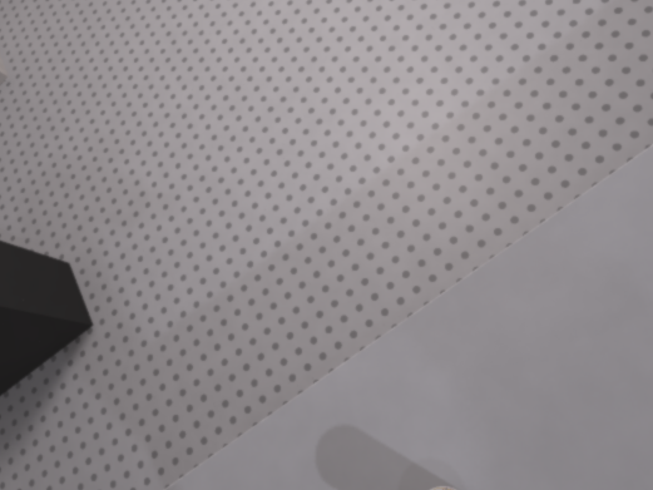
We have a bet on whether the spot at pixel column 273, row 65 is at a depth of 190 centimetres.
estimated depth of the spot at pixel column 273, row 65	165.7 centimetres
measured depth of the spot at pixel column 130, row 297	159.5 centimetres
